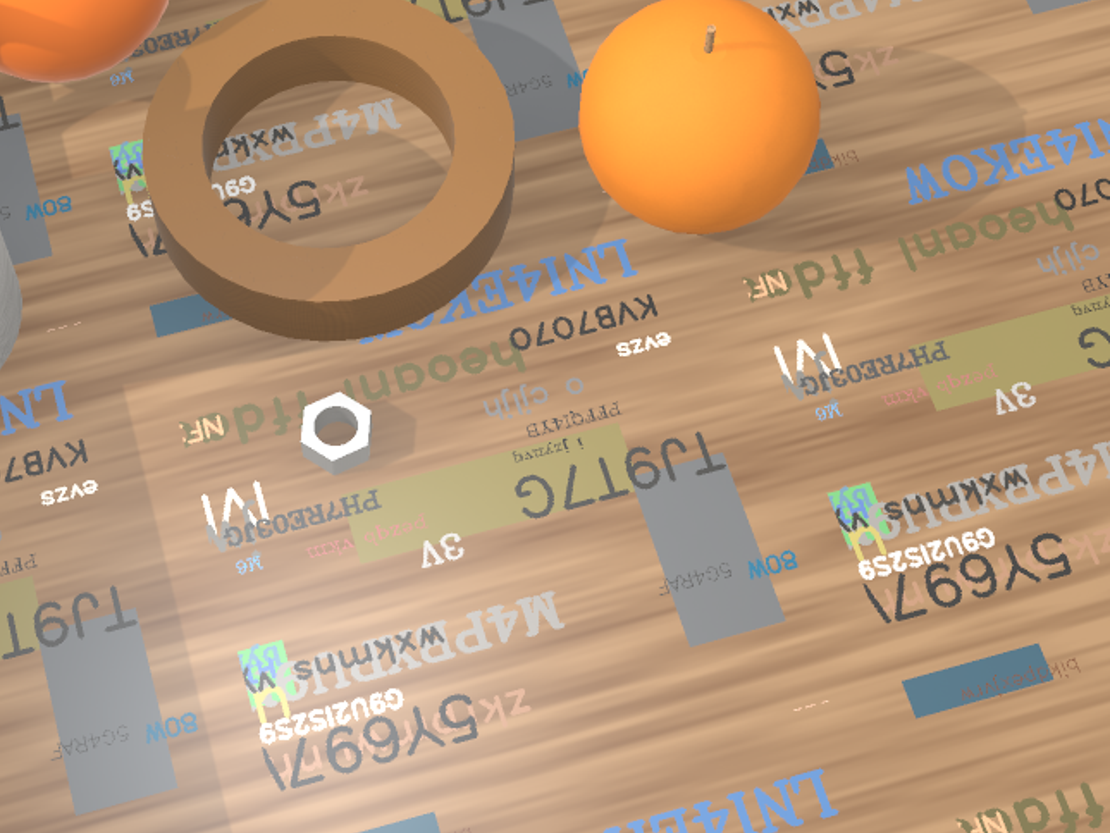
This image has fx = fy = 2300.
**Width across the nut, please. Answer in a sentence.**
The nut measures 2 centimeters across.

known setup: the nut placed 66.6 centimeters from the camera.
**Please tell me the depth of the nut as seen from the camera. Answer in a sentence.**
Along the camera's viewing axis, the nut is 66.6 centimeters out.

